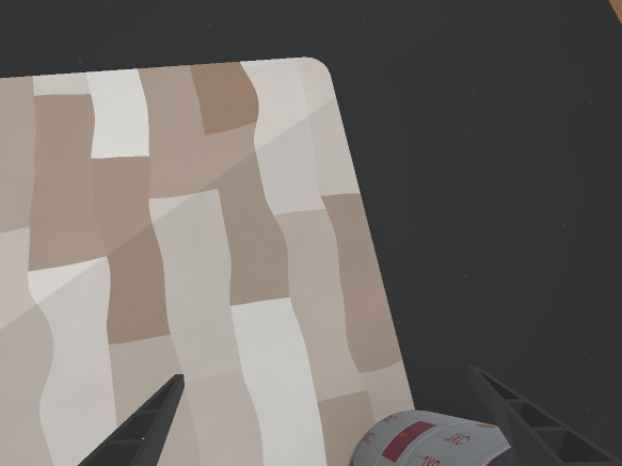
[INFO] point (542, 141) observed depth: 31 centimeters
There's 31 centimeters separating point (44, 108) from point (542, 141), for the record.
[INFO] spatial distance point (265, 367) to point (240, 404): 2 centimeters
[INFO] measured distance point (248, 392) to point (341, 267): 8 centimeters
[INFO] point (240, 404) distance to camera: 23 centimeters
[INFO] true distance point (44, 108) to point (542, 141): 31 centimeters
